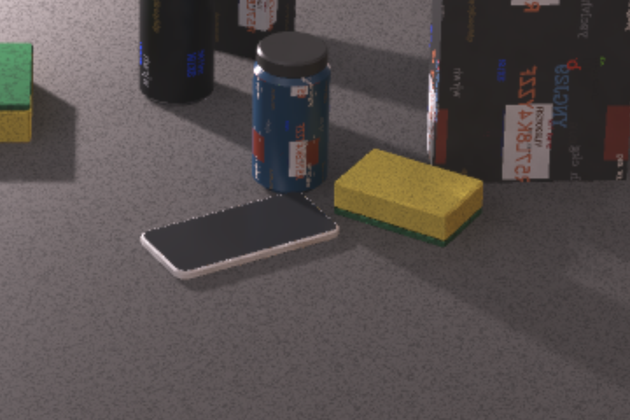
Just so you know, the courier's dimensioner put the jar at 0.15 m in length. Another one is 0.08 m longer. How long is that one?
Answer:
0.23 m.
